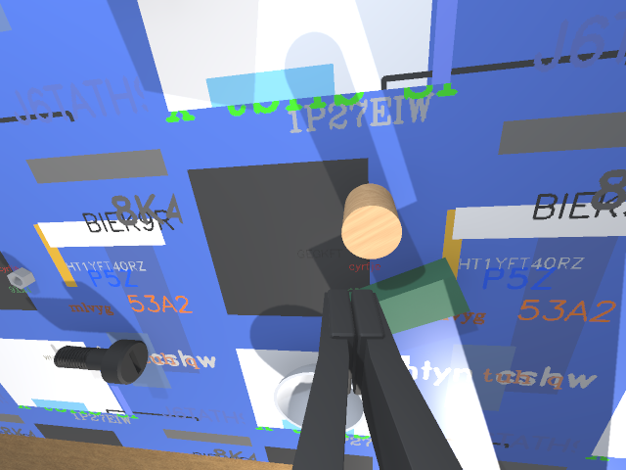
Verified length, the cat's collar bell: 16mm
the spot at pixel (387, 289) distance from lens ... 209mm
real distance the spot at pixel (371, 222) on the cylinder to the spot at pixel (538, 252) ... 123mm
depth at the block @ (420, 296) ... 197mm
